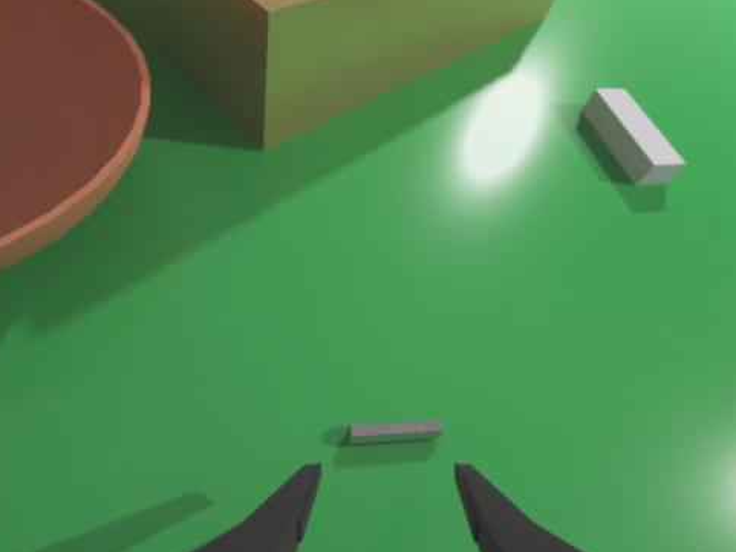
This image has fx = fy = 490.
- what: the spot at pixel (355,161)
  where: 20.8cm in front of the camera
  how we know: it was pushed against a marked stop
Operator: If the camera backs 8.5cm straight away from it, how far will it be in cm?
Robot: 29.3cm
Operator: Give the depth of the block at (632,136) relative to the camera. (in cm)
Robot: Around 23.7cm
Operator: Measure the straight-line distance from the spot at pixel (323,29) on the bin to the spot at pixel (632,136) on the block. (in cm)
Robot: Around 15.9cm
